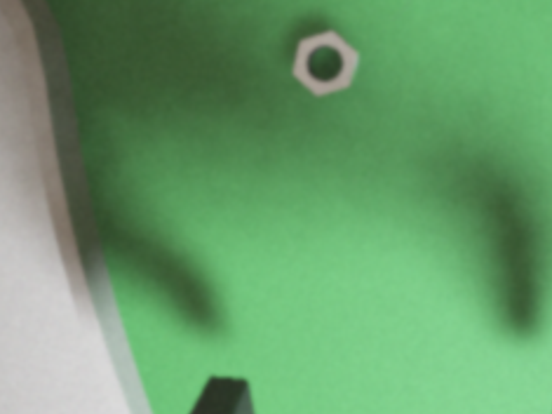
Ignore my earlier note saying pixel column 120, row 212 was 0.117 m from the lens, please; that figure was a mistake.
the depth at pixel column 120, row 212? About 0.139 m.
